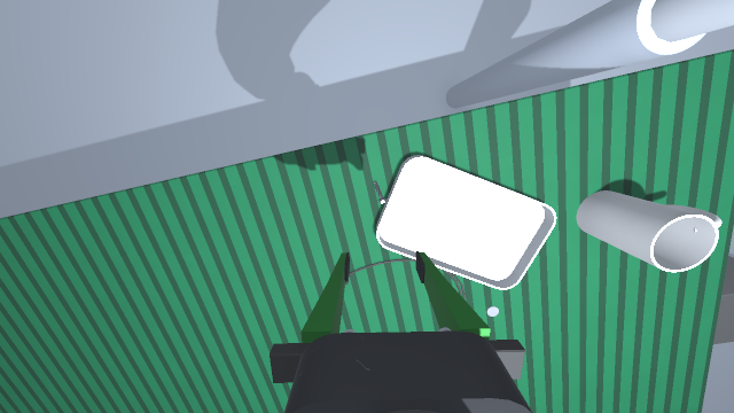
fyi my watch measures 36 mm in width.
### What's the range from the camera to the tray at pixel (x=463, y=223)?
Around 393 mm.

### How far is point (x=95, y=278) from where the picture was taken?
About 443 mm.

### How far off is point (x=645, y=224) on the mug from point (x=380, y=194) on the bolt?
Straight line: 306 mm.

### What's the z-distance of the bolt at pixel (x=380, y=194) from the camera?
Around 380 mm.

